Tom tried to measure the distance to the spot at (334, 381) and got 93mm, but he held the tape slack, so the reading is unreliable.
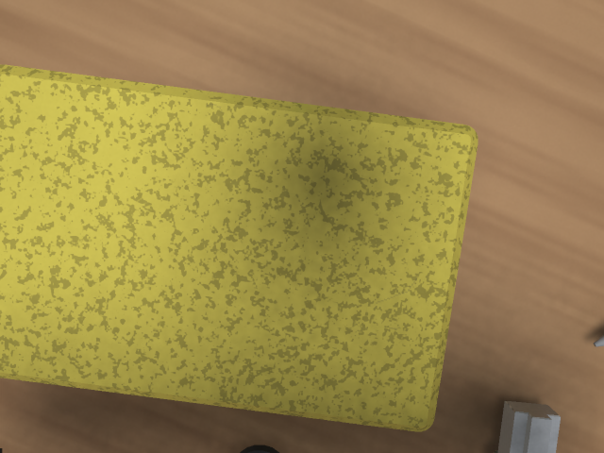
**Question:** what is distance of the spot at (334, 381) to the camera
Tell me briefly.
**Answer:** About 92mm from the camera.

